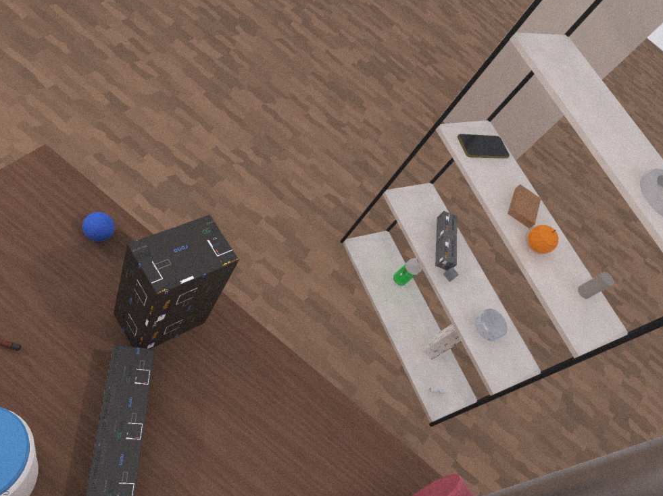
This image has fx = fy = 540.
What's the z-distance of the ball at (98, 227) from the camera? 704 mm
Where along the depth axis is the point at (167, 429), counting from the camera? 648 mm
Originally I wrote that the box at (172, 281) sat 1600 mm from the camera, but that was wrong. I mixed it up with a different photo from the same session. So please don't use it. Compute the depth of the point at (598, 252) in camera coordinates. 2416 mm
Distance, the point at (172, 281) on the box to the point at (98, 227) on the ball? 219 mm
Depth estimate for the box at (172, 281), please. 550 mm
